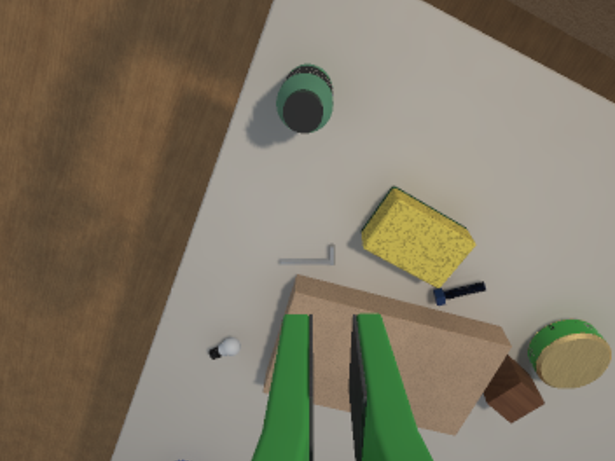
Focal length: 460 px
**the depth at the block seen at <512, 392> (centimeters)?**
52.7 cm

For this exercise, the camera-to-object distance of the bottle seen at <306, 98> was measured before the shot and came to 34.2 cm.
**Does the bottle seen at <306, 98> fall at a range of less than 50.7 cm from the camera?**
Yep

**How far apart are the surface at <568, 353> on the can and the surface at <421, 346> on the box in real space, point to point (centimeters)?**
17 cm

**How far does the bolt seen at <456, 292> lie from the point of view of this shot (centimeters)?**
51.2 cm

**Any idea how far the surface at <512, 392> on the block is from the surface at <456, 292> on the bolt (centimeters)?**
14.1 cm

